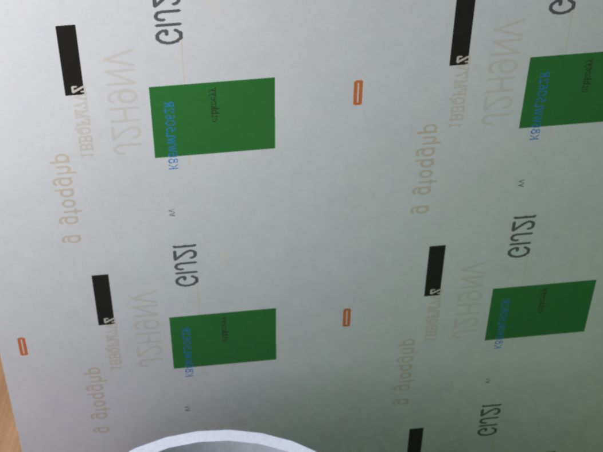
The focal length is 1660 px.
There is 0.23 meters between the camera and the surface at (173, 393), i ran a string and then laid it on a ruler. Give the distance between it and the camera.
0.23 meters.
